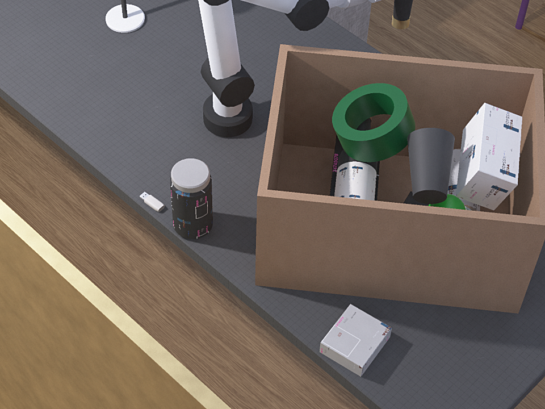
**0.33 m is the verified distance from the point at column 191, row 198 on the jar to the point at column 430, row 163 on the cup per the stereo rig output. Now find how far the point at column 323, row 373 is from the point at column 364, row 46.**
0.78 m

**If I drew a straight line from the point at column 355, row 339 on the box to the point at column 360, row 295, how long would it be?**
0.09 m

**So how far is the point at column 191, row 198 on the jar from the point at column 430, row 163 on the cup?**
0.33 m

